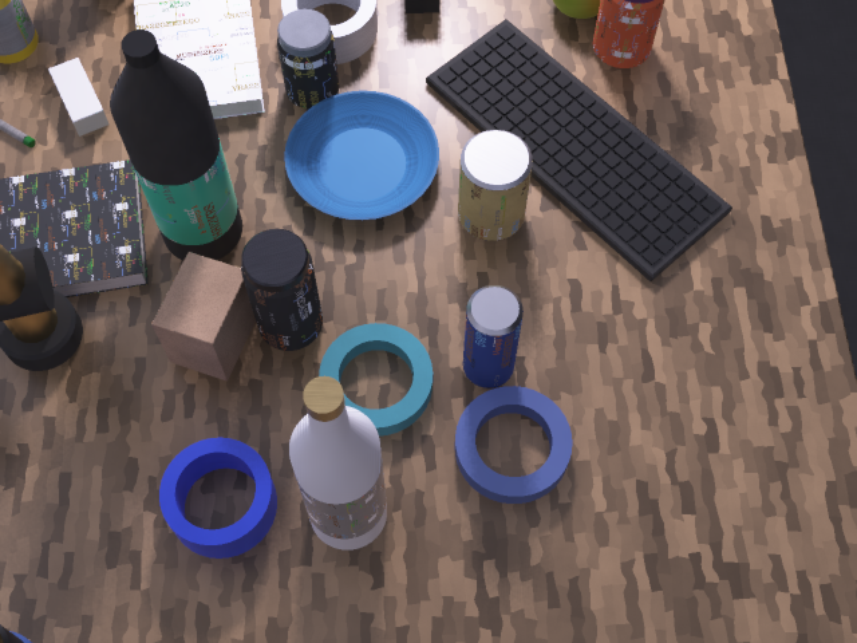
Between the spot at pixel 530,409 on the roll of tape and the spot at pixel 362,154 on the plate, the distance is 36.3 centimetres.
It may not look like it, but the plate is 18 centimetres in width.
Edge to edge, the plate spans 18 centimetres.
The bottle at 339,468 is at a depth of 96.6 centimetres.
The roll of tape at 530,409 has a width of 11.9 centimetres.
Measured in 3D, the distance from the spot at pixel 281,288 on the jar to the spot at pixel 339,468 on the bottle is 23.4 centimetres.
